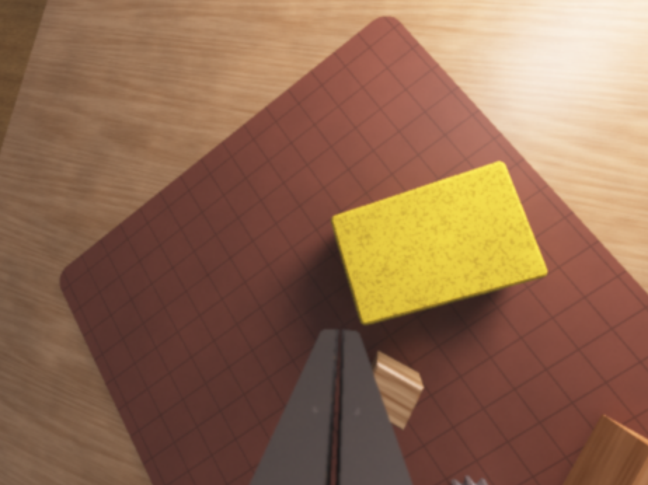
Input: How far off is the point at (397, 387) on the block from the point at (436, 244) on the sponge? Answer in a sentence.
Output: From the point at (436, 244) on the sponge to the point at (397, 387) on the block it is 10 centimetres.
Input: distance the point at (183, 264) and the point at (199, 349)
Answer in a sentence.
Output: The distance from the point at (183, 264) to the point at (199, 349) is 8 centimetres.
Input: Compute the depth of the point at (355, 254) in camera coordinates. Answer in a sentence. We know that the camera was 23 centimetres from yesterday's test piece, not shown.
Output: Along the camera's viewing axis, the point at (355, 254) is 18 centimetres out.
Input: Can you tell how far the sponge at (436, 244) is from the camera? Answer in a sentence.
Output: The distance between the lens and the sponge at (436, 244) is 17 centimetres.
